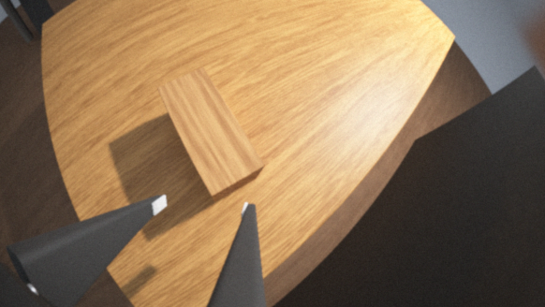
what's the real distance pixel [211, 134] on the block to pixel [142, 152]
around 10.5 centimetres

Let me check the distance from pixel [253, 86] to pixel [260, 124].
around 5.8 centimetres

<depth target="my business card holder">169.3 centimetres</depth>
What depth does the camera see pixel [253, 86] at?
around 27.5 centimetres

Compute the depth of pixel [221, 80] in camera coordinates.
around 26.8 centimetres

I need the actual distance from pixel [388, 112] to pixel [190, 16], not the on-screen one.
around 38.1 centimetres

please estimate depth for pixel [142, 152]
around 21.6 centimetres

